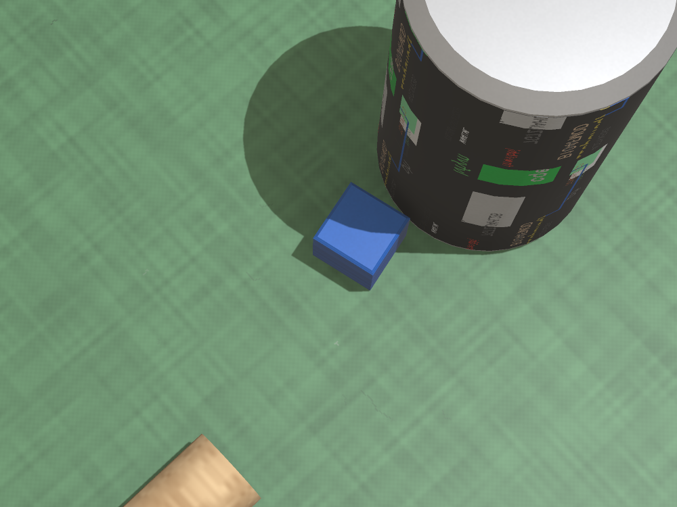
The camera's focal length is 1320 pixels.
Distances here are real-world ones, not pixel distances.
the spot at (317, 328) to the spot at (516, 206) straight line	0.077 m
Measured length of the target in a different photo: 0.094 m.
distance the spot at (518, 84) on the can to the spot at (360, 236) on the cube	0.106 m
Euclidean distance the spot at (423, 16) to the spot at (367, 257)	0.105 m
